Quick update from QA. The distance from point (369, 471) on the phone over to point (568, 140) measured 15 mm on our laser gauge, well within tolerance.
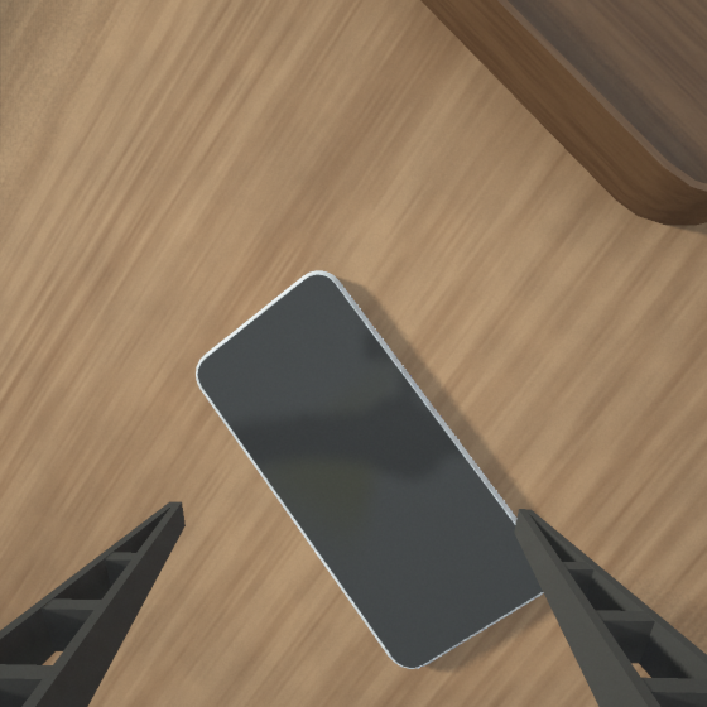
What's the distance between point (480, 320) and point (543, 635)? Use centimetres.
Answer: About 13.2 cm
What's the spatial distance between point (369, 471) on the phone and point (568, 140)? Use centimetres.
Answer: Roughly 15.1 cm. The 15 mm figure must have the wrong number or unit.
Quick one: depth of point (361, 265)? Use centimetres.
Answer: About 15.7 cm
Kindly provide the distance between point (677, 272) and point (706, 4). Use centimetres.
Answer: About 9.8 cm
